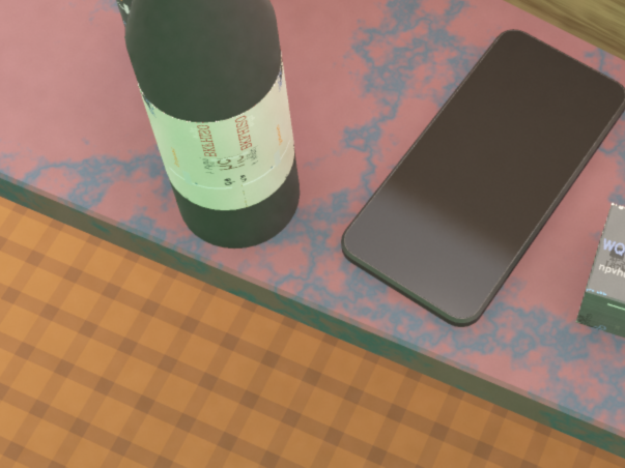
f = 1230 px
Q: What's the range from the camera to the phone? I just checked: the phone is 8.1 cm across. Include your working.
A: Physical size: about 8.1 cm (from the question)
Opposite edges: (424, 130), (549, 217)
Size in the image = sqrt((549 - 424)^2 + (217 - 130)^2) = 152 px
Distance = focal length * physical size / size in the image = 1230 * 8.1 / 152 = 65.5 cm
